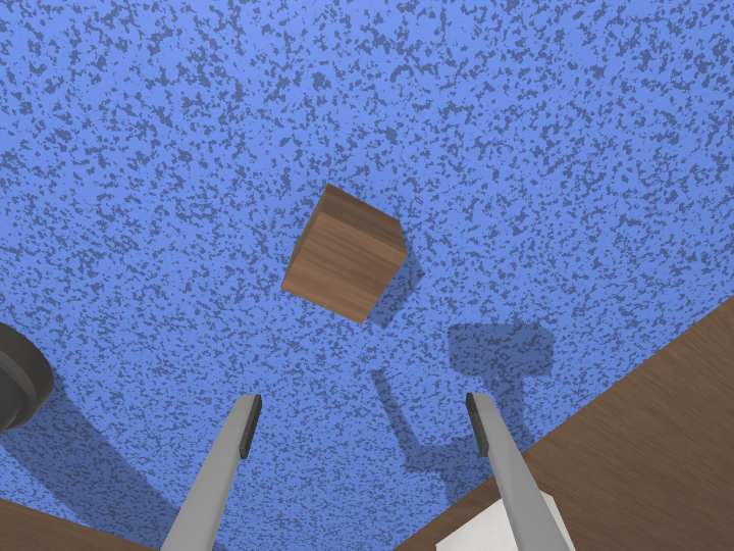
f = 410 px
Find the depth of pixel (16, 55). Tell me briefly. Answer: Close to 0.191 metres.
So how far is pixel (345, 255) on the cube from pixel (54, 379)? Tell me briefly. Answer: Straight line: 0.241 metres.
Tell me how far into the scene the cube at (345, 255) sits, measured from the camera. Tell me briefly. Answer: The cube at (345, 255) sits about 0.192 metres away.
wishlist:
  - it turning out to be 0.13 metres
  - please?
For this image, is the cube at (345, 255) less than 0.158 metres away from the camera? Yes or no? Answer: No.
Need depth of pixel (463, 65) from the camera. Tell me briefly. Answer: Close to 0.196 metres.
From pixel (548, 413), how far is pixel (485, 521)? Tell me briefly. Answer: Estimated: 1.605 metres.
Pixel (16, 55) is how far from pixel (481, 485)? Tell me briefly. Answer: Estimated: 1.768 metres.
